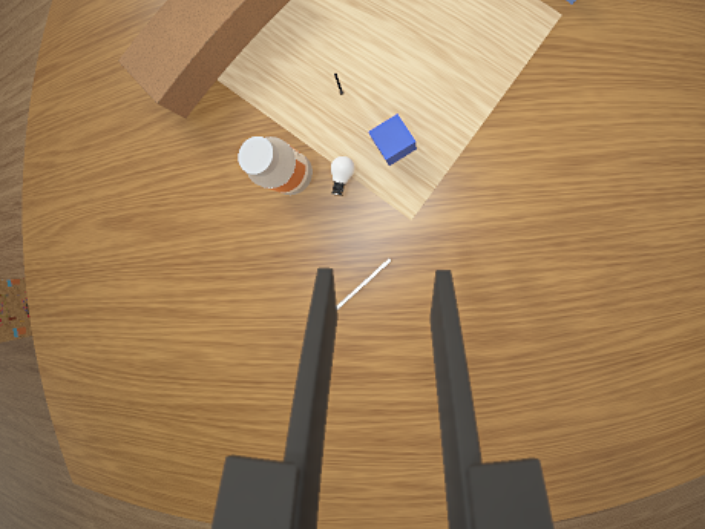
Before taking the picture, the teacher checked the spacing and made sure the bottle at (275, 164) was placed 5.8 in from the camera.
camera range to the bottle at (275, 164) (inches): 5.8
